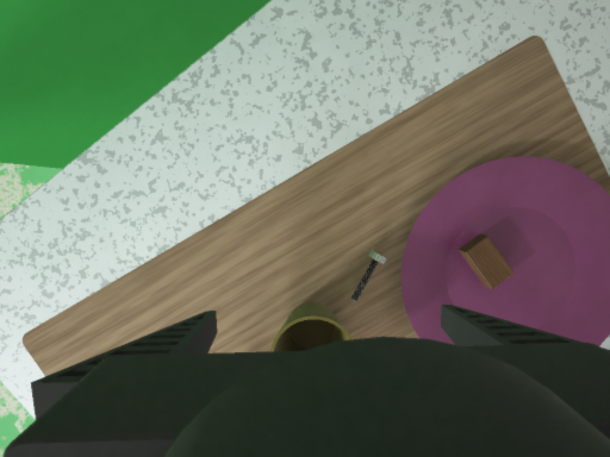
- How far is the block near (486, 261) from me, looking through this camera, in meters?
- 0.364 m.
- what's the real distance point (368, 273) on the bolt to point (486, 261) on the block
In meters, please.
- 0.122 m.
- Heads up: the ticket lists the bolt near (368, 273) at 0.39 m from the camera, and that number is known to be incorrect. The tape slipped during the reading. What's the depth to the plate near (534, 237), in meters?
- 0.38 m.
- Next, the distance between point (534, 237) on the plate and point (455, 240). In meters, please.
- 0.085 m.
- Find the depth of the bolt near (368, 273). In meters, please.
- 0.375 m.
